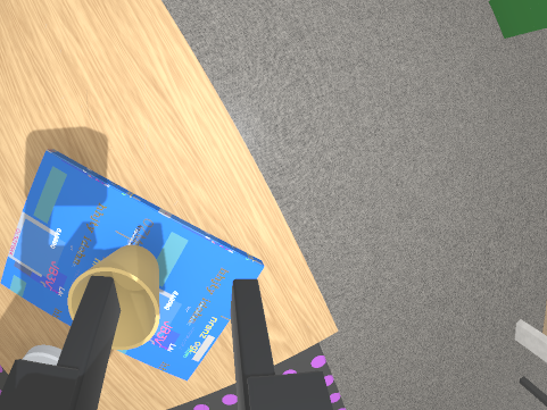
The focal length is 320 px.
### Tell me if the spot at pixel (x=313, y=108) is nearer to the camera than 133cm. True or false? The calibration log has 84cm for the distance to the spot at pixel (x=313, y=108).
True

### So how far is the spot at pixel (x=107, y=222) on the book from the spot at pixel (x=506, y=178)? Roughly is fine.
Roughly 136cm

